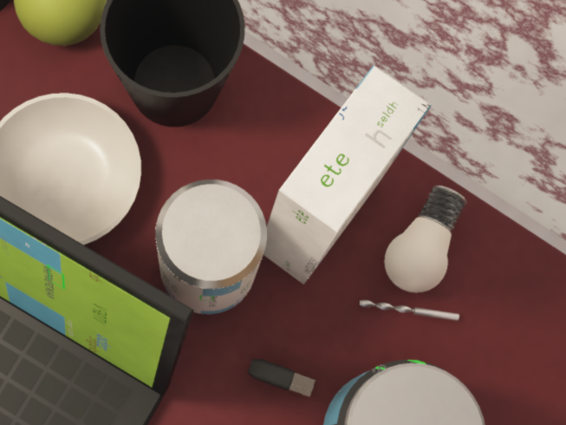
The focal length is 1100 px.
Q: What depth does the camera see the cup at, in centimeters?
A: Roughly 79.1 centimetres.
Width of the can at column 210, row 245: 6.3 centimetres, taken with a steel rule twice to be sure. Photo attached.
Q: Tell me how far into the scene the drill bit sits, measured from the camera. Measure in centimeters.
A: Roughly 75 centimetres.
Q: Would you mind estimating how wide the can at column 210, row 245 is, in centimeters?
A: 6.3 centimetres.
